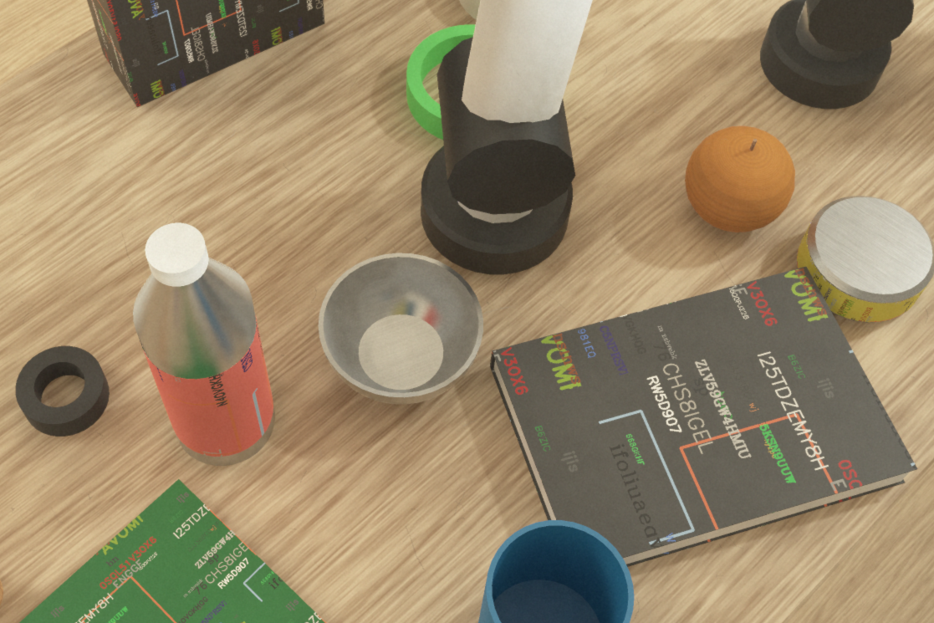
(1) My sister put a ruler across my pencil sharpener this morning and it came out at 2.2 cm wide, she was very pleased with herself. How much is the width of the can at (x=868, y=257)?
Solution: 8.4 cm
